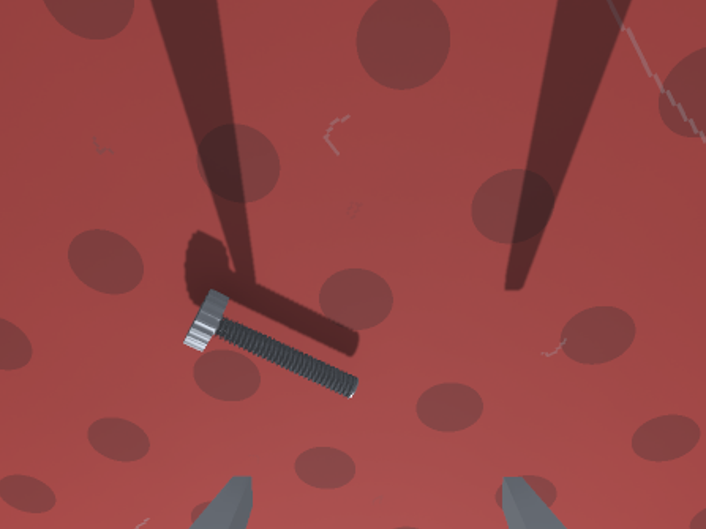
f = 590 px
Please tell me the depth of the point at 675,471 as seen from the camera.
172 millimeters.

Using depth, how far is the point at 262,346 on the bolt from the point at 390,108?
64 millimeters.

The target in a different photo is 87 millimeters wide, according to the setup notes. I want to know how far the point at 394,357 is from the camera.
155 millimeters.

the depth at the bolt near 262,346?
144 millimeters.

